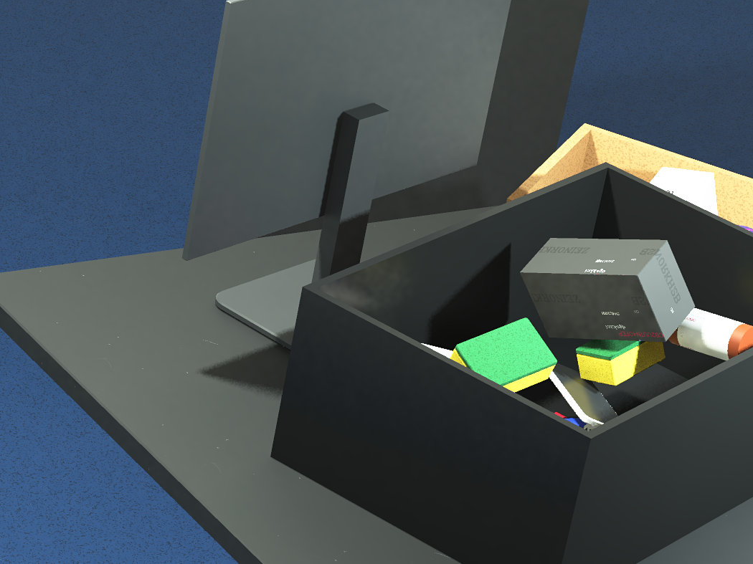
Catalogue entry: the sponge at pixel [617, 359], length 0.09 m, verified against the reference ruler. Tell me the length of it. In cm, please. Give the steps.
Physical span = 9.0 cm (given)
No estimate is needed, so the answer is 9.0 cm.
